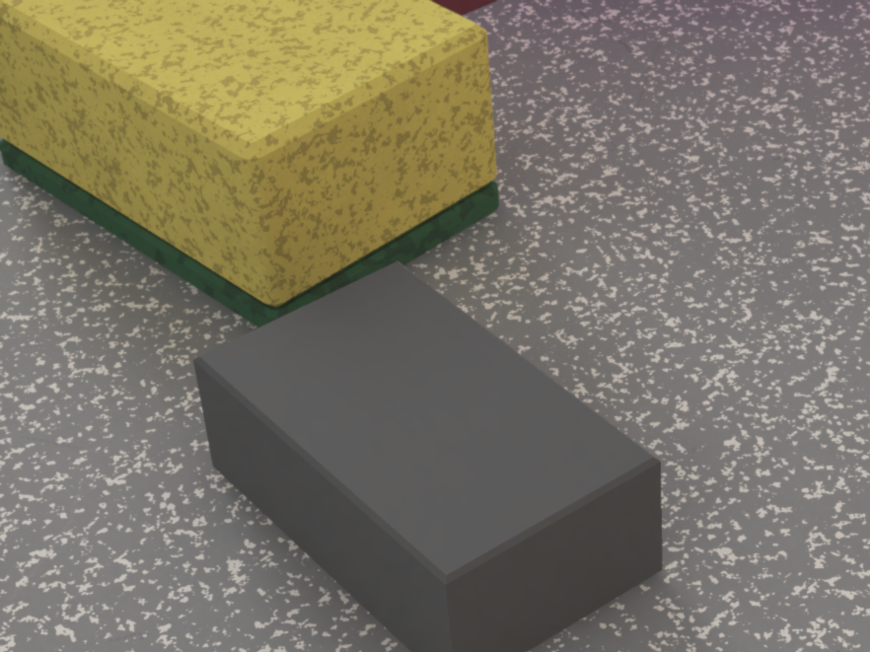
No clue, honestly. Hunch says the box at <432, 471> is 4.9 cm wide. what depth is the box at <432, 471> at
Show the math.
True size ≈ 4.5 cm
Opposite edges: (327, 573), (526, 359)
Size in the image = √((526 - 327)² + (573 - 359)²) = 292 px
Focal length ≈ 2250 px
Distance from the camera = focal length · true size / size in the image = 2250 · 4.5 / 292 = 34.7 cm
